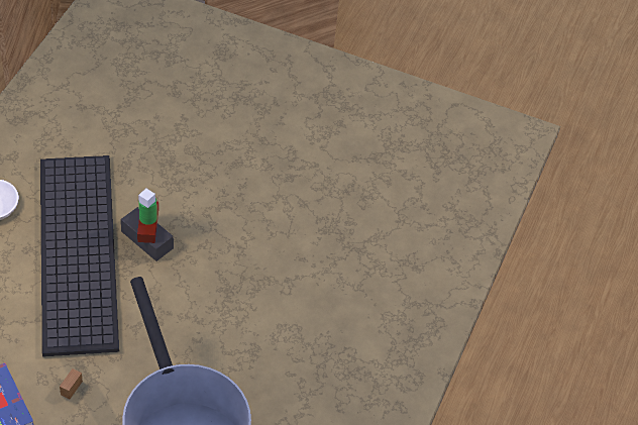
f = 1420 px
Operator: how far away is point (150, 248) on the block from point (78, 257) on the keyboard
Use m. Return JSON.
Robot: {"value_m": 0.13}
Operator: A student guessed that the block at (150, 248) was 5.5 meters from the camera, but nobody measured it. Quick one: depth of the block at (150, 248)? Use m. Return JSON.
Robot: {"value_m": 2.52}
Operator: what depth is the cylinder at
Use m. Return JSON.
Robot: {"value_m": 2.49}
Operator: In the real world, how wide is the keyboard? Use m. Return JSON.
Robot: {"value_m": 0.13}
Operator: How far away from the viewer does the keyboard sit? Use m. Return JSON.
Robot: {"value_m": 2.52}
